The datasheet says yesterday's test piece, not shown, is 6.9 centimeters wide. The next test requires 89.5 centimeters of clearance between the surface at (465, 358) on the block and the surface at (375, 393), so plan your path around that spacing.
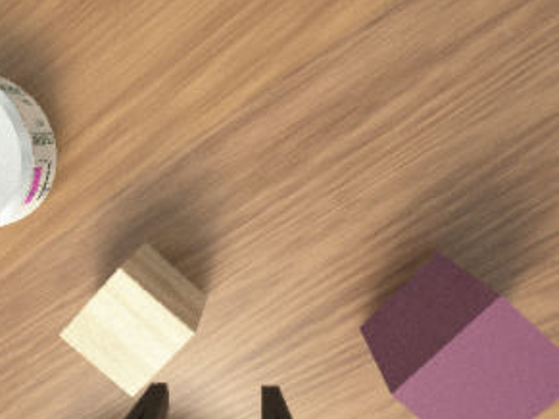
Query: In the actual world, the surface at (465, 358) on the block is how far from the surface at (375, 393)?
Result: 9.3 centimeters
